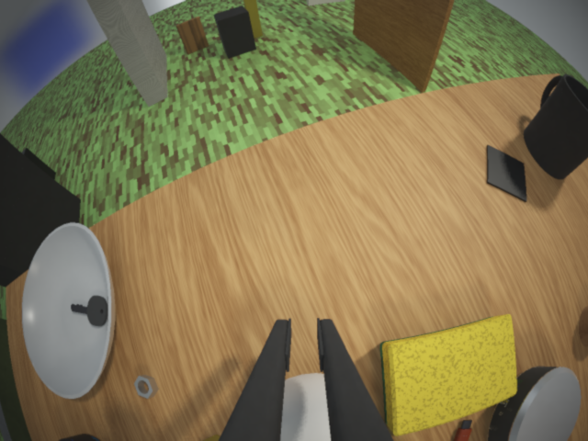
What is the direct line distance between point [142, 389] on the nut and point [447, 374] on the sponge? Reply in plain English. Roughly 21.1 cm.
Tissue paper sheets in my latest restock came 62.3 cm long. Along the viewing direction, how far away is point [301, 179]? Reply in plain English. It's roughly 20.2 cm from the lens.
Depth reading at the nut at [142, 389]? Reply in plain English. Its depth is about 14.3 cm.
